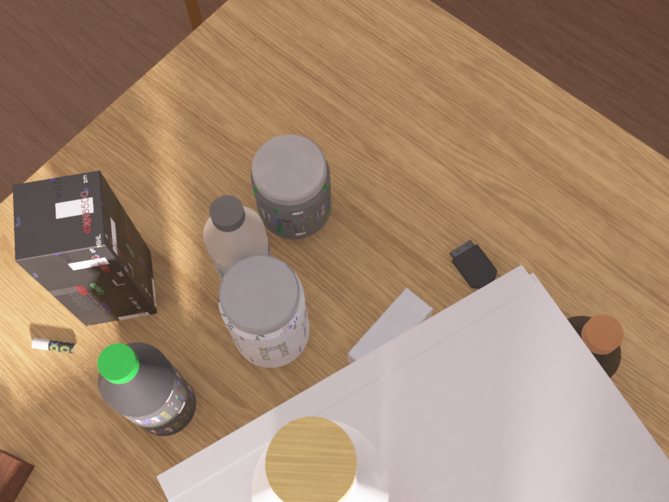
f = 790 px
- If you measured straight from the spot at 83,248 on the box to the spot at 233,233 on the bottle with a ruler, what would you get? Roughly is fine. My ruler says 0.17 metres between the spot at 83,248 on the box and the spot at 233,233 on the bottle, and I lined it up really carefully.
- Straight line: 0.17 metres.
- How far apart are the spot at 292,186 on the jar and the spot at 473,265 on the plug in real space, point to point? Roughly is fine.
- It comes to 0.28 metres.
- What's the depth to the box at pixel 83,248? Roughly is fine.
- Depth: 0.86 metres.
